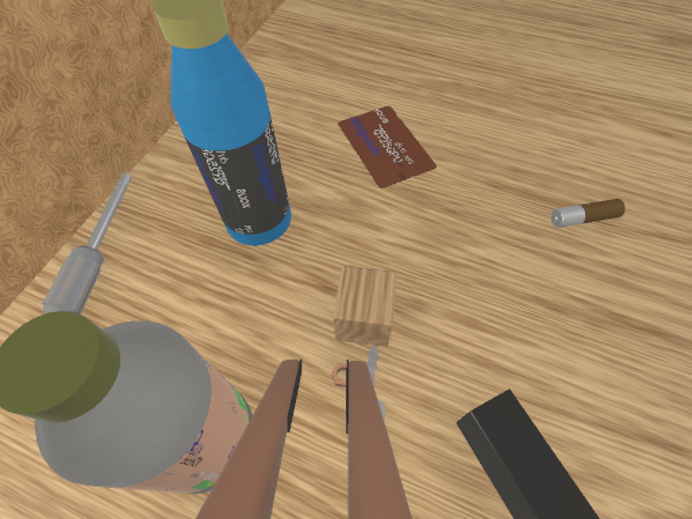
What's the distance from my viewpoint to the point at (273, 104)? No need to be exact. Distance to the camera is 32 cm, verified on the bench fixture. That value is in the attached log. 32 cm
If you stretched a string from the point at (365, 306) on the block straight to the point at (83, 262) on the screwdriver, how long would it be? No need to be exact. roughly 16 cm
